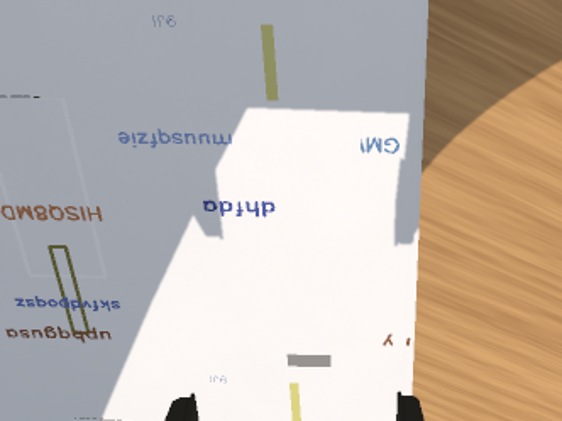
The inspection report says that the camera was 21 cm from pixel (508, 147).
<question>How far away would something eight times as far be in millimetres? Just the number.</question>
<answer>1680</answer>
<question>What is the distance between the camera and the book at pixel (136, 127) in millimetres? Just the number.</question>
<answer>202</answer>
